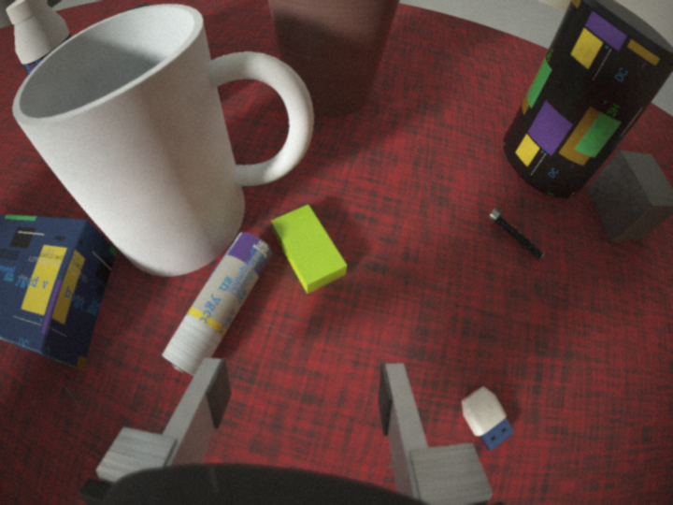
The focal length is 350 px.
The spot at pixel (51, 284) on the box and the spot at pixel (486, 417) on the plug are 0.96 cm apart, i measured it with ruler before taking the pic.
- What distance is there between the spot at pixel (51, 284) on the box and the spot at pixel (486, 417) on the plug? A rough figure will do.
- About 19 cm, going by the photo. Is 0.96 cm a typo?
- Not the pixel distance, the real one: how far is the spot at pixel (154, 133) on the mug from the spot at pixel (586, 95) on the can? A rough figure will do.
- 19 cm
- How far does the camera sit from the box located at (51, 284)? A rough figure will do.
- 12 cm
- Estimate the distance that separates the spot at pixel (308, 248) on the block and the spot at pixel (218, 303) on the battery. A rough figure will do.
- 5 cm
